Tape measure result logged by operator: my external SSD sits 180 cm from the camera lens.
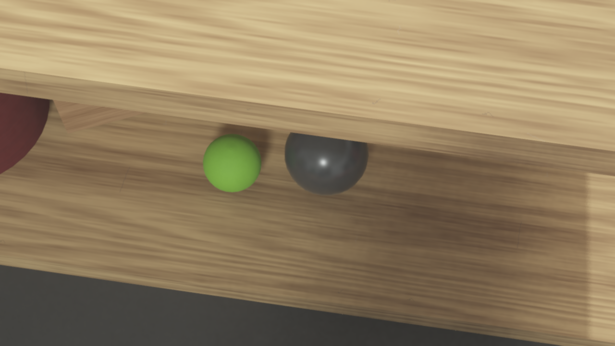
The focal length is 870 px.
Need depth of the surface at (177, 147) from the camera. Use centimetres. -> approximately 43.1 cm
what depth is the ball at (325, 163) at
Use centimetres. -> approximately 39 cm
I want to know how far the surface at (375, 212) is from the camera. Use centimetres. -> approximately 41.8 cm
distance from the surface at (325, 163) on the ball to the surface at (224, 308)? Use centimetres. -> approximately 8.5 cm
